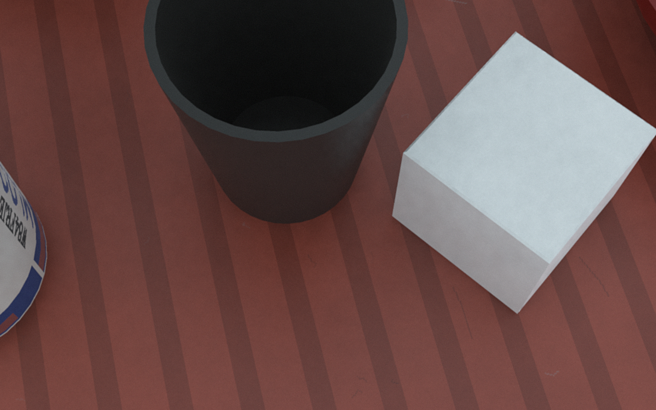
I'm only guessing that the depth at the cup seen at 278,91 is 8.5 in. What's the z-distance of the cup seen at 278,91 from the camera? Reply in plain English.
It's about 13 in away.

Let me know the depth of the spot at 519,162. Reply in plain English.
10.8 in or so.

